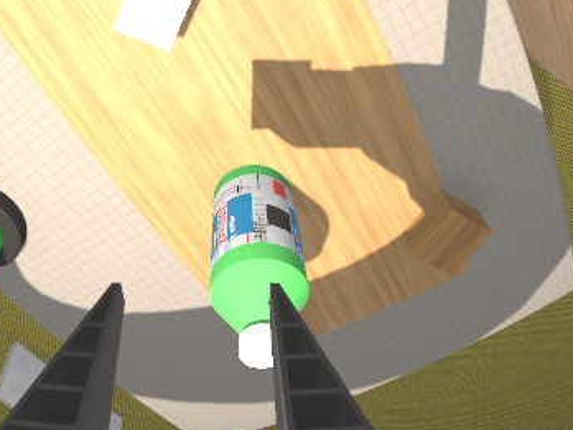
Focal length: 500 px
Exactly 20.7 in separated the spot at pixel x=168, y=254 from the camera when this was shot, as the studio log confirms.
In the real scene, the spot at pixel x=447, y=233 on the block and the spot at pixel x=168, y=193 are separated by 11 in, point to point.
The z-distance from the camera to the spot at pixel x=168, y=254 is 20.7 in.
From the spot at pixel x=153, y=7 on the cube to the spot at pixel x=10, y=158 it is 9 in.
